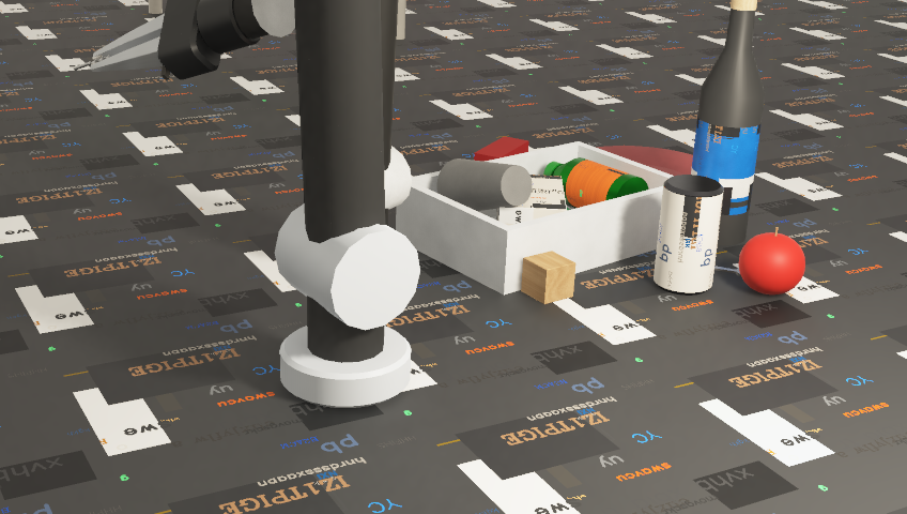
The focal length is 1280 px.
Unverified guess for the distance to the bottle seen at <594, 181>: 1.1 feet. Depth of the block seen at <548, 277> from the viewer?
about 4.5 feet
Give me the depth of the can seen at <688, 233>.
about 4.6 feet
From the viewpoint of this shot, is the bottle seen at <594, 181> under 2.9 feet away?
no
